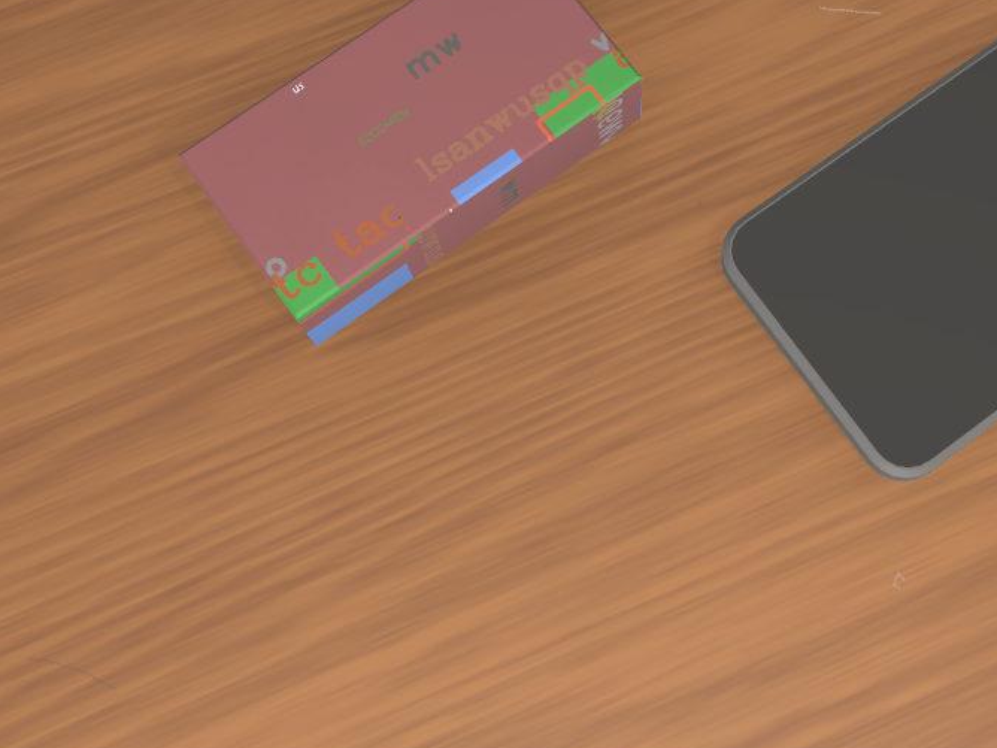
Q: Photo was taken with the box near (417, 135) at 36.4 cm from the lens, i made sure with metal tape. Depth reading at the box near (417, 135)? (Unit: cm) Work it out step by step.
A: Distance ≈ 36.4 cm (given)
No estimate is needed, so the answer is 36.4 cm.
